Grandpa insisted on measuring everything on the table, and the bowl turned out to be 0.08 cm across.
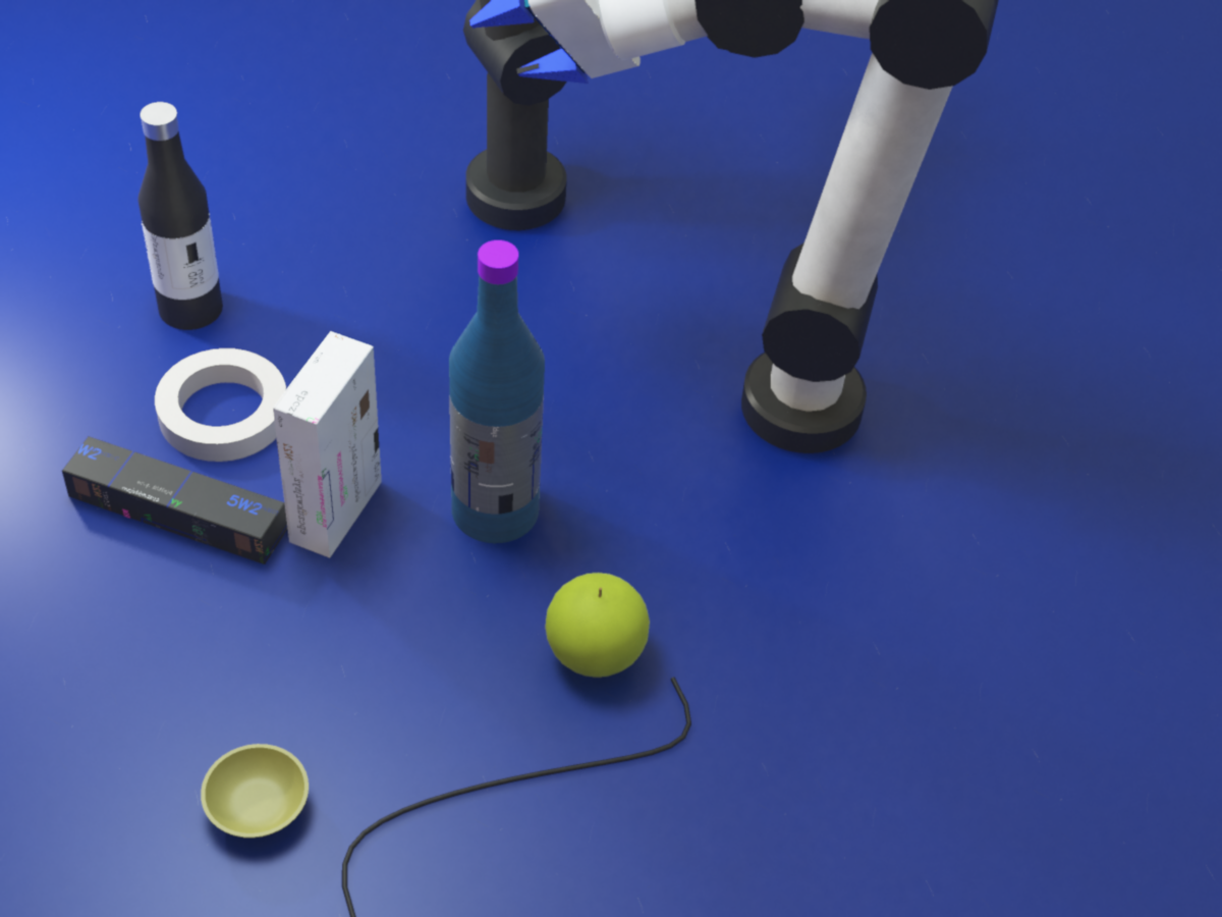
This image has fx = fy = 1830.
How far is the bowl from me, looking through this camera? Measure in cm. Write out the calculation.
0.08 cm can't be right, so I'll go by the picture.
Physical size ~ 8.0 cm
Edge pixels: (201, 790), (308, 790)
Size in pixels = 308 - 201 = 107 px
Distance from the camera = focal length * physical size / size in pixels = 1830 * 8.0 / 107 = 136.8 cm
